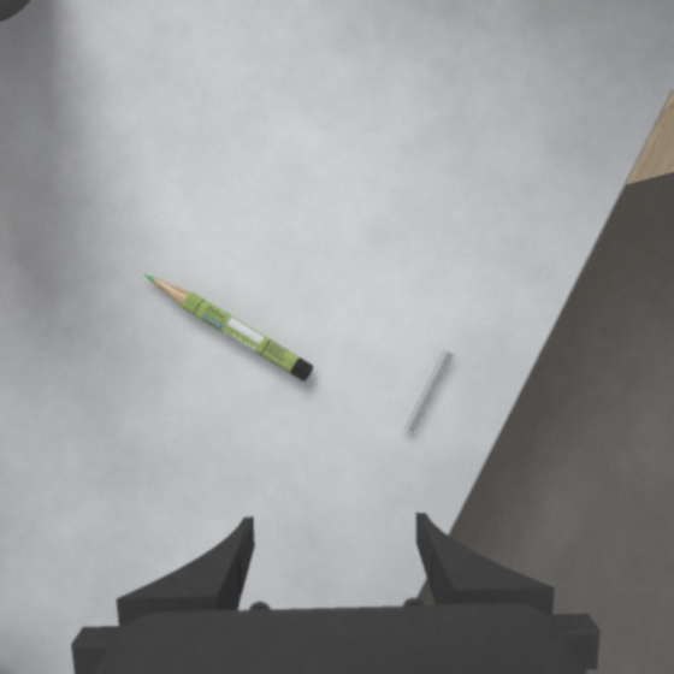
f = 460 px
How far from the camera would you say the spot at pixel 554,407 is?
The spot at pixel 554,407 sits about 41.5 cm away.

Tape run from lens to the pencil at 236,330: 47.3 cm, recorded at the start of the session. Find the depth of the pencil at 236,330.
That's 47.3 cm.

